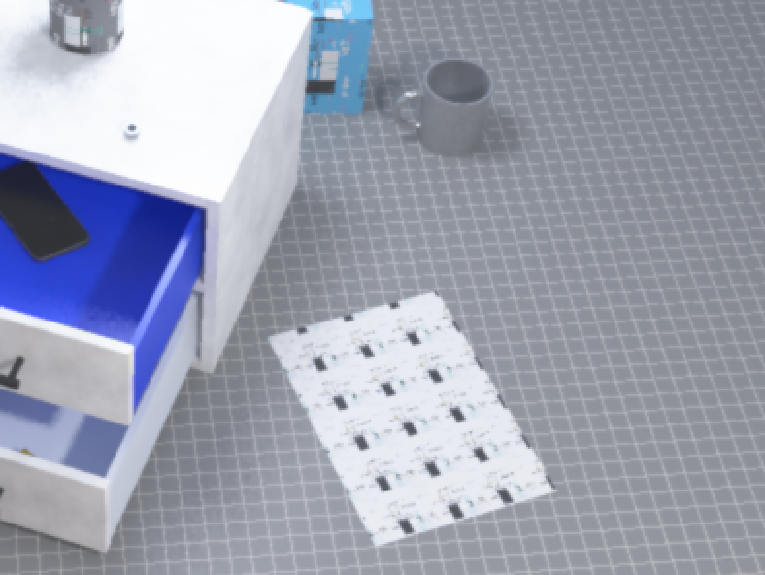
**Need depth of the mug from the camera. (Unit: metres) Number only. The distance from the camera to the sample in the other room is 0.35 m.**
2.27

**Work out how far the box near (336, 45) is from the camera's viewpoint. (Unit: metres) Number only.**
2.29

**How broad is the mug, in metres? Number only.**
0.12

